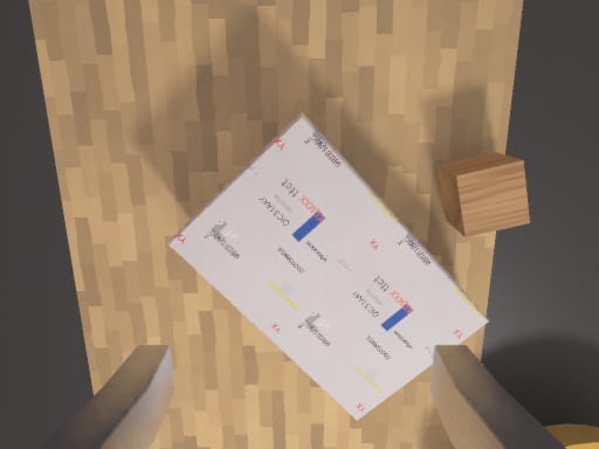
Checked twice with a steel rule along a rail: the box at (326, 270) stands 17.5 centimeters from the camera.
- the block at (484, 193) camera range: 17.6 centimeters
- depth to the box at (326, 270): 17.5 centimeters
